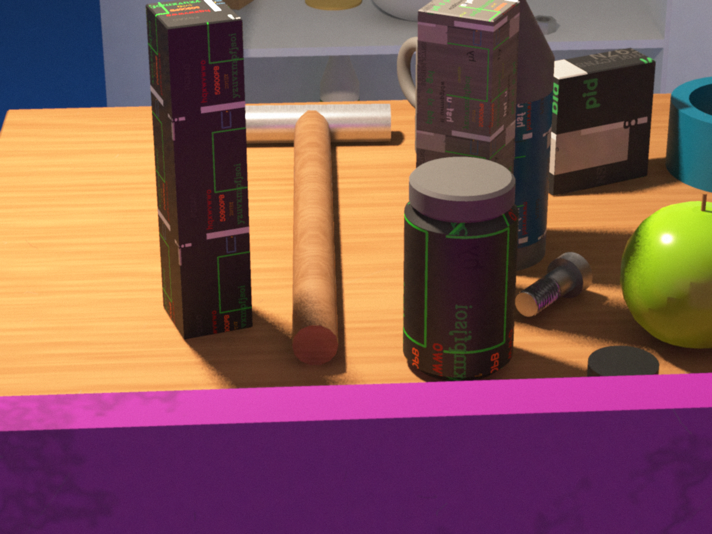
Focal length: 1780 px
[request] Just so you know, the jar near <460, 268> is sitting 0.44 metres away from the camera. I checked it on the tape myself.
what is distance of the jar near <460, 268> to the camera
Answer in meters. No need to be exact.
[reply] 0.44
